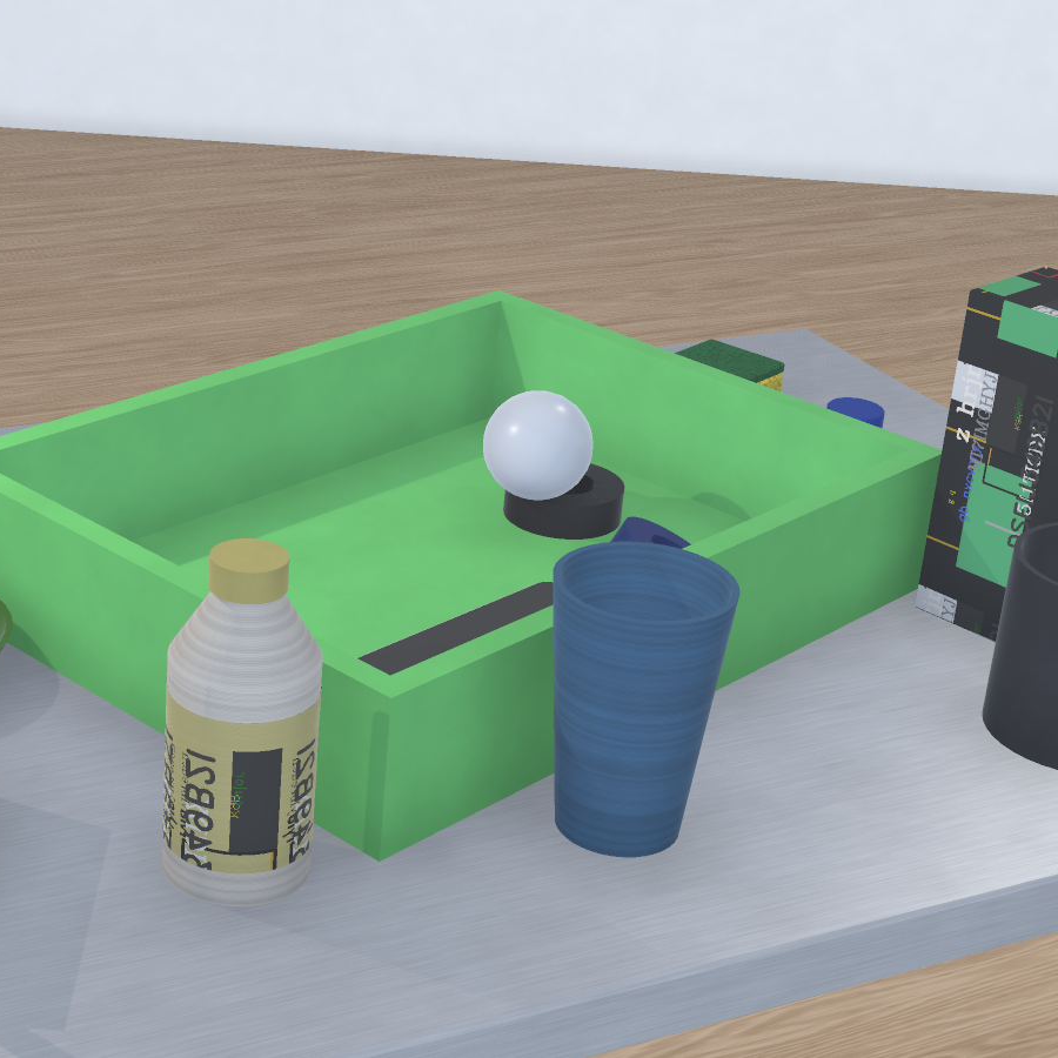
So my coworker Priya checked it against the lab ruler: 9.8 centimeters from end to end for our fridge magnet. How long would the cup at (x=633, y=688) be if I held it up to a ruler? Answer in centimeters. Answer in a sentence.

My estimate is 12.7 centimeters.

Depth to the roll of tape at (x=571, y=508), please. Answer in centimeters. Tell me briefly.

Approximately 122.7 centimeters.

